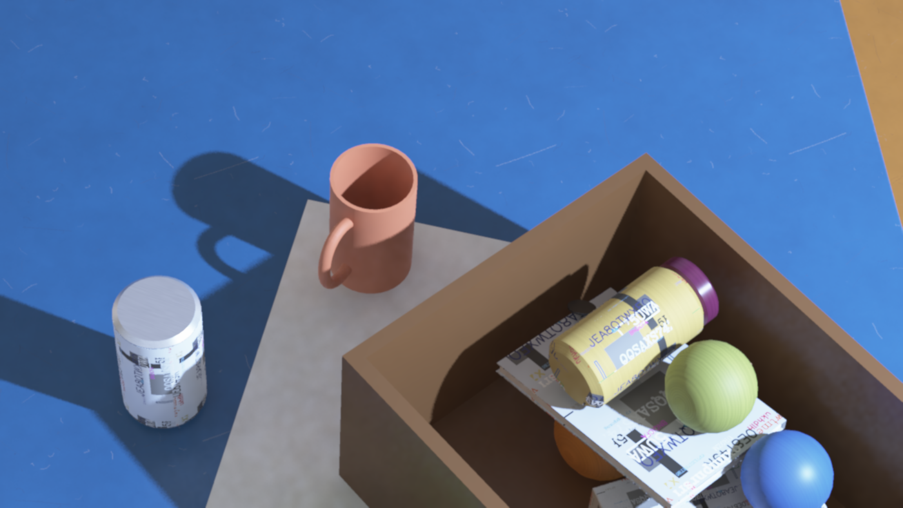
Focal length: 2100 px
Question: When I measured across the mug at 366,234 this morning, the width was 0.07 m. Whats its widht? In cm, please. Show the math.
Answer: Actual size = 7.0 cm, as given
There's nothing to calculate: the width is 7.0 cm.
